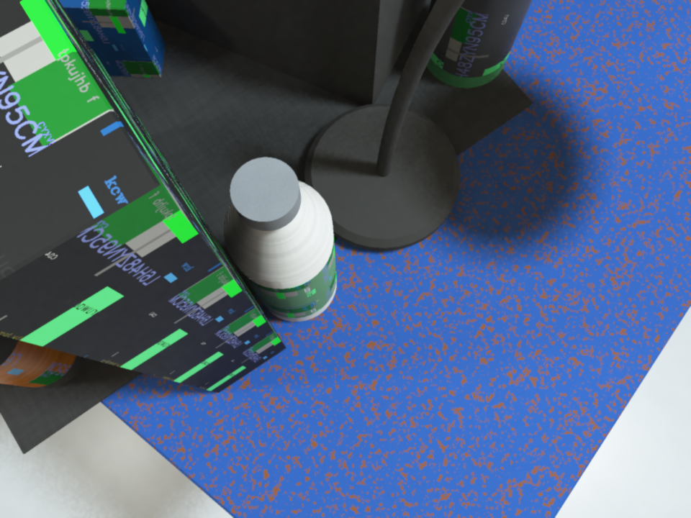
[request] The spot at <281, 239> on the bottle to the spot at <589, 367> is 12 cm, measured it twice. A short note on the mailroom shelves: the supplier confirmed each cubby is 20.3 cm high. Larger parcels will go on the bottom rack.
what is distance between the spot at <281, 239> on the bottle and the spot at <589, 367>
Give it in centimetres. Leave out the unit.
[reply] 12
